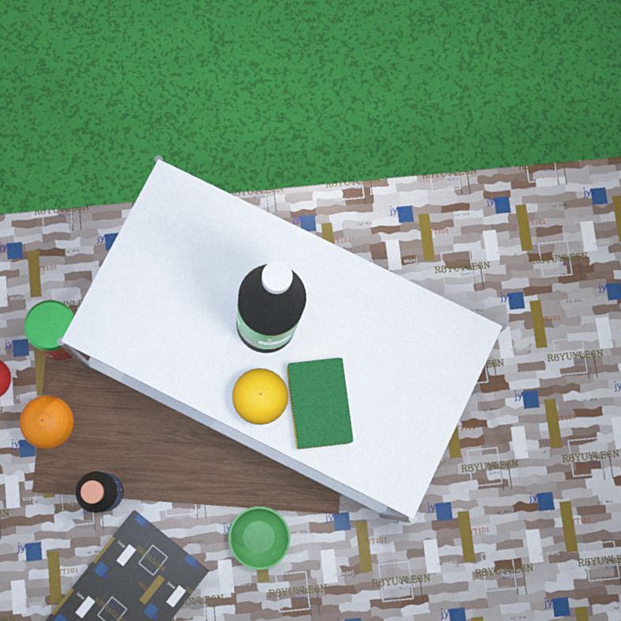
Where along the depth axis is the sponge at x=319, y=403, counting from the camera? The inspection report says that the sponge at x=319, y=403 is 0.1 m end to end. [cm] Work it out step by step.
Physical span = 10.0 cm, as given
Edges: (314, 360), (325, 446)
Span in the image = √((325 − 314)² + (446 − 360)²) = 87 px
Focal length ≈ 1050 px
Distance = focal length × physical span ÷ span in the image = 1050 × 10.0 ÷ 87 = 120.7 cm
